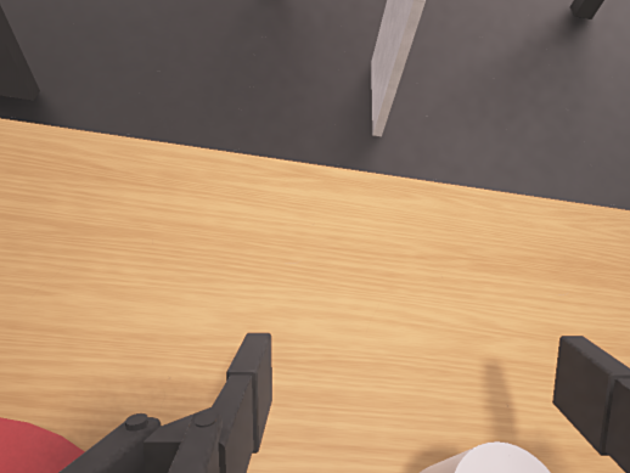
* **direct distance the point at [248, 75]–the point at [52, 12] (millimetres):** 806
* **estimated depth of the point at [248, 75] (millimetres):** 1690
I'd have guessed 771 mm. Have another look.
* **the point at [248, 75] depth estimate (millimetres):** 1690
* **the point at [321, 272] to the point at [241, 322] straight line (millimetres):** 48
